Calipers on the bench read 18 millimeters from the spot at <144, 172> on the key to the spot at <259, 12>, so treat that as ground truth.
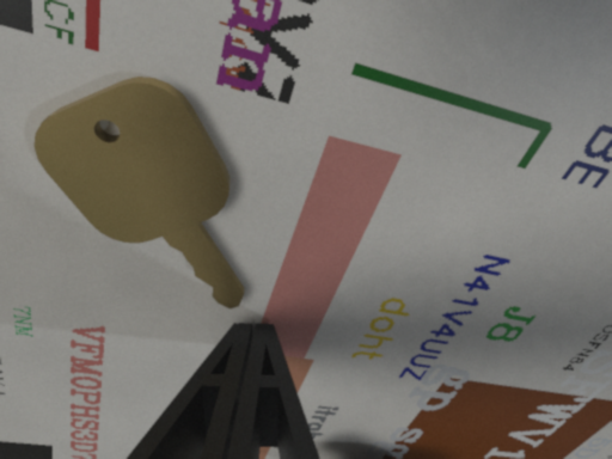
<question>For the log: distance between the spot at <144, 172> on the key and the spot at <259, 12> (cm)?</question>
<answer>1.8 cm.</answer>
